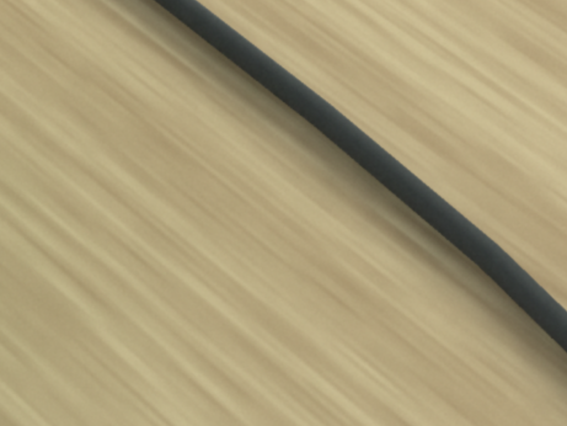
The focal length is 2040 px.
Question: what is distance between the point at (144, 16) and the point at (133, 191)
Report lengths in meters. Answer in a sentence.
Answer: It's about 0.036 m.

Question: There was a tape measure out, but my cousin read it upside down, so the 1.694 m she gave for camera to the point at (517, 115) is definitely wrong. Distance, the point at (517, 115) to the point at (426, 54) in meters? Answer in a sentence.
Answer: My estimate is 0.018 m.

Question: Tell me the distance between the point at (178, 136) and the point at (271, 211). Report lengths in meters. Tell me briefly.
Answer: ~0.02 m

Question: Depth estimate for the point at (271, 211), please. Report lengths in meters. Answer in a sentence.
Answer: I'd say 0.287 m.

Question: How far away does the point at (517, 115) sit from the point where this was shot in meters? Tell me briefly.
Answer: 0.299 m, roughly.

